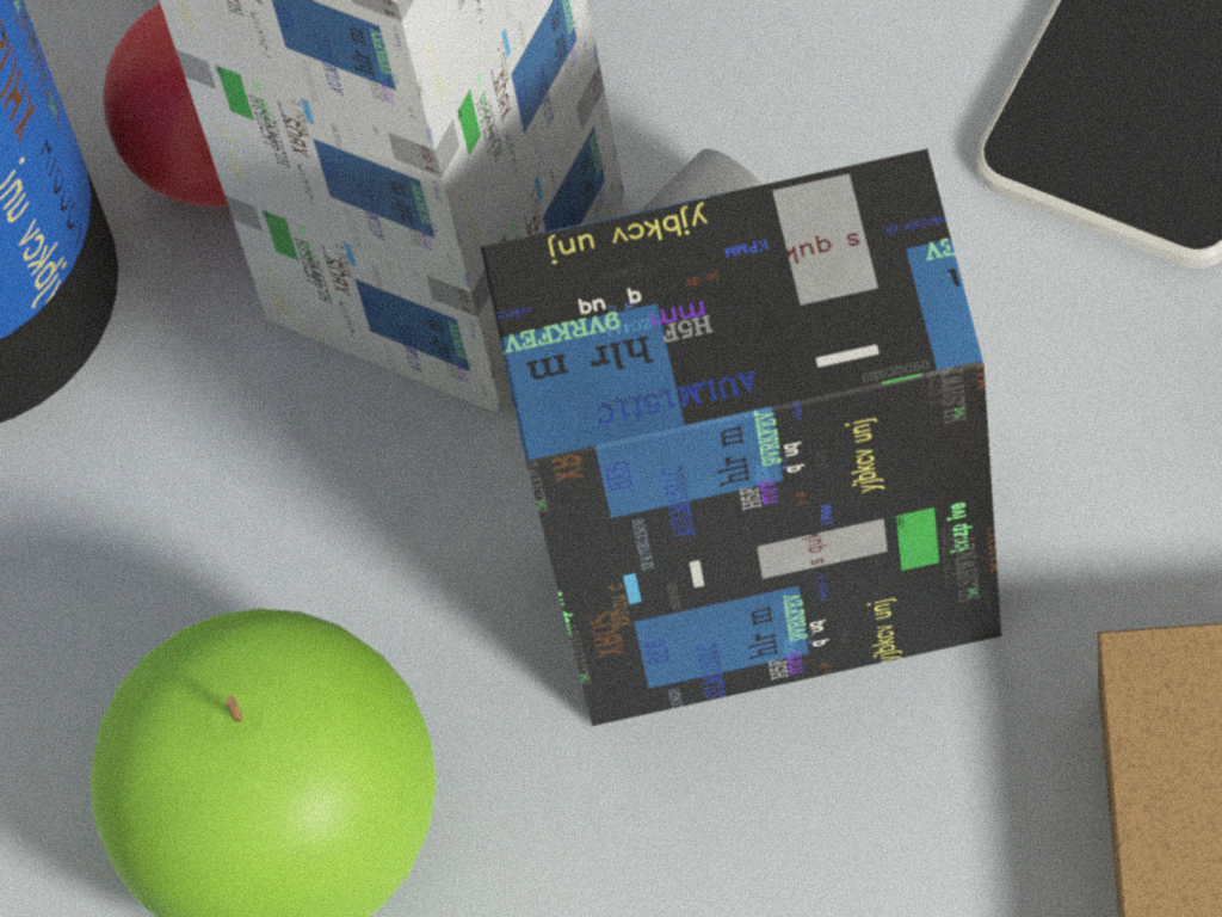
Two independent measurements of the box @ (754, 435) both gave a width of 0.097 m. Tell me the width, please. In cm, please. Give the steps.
Actual size ≈ 9.7 cm (your figure)
Answer: 9.7 cm
